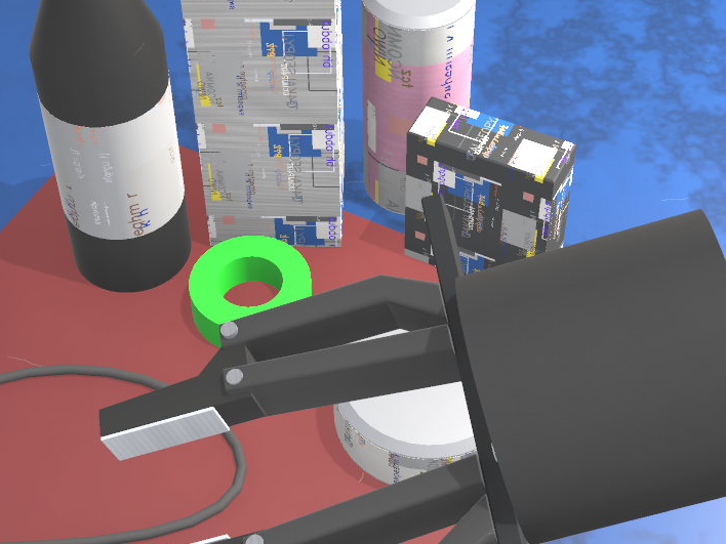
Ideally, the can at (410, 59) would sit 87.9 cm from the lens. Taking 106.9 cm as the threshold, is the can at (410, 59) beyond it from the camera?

no

